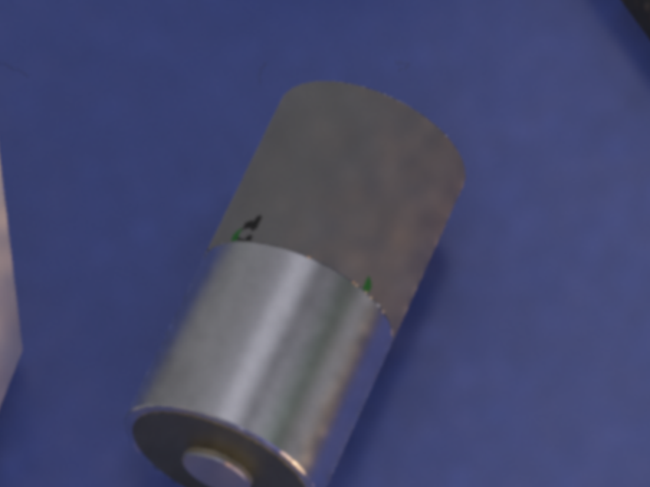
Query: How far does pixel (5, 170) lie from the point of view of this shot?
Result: Around 0.411m
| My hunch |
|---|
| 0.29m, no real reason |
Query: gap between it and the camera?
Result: Around 0.411m
